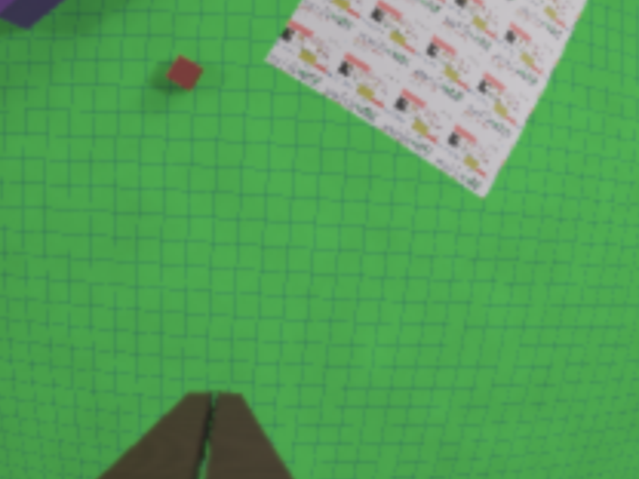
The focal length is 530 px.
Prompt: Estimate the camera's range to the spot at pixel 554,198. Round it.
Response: Around 44 centimetres.

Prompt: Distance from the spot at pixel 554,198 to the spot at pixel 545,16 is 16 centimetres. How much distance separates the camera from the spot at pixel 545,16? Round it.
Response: Around 41 centimetres.

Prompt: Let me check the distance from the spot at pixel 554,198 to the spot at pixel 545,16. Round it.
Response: 16 centimetres.

